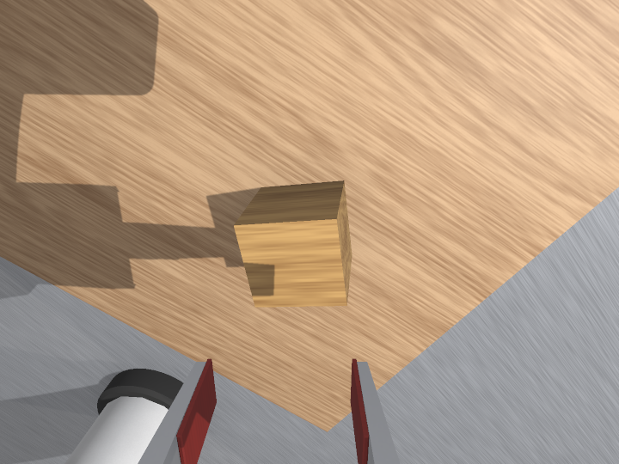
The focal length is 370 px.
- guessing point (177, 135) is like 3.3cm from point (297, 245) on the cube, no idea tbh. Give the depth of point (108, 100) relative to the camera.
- 20.4cm.
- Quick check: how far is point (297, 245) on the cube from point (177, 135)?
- 9.7cm.
